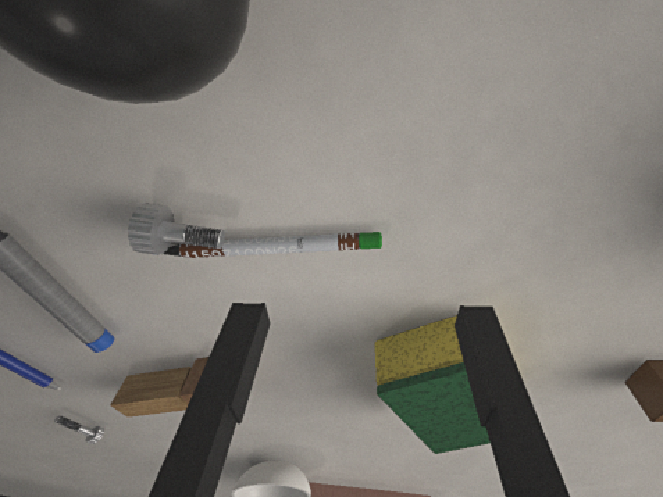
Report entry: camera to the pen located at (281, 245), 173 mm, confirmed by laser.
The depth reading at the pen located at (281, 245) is 173 mm.
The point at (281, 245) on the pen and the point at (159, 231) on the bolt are 56 mm apart.
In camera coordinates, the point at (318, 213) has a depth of 168 mm.
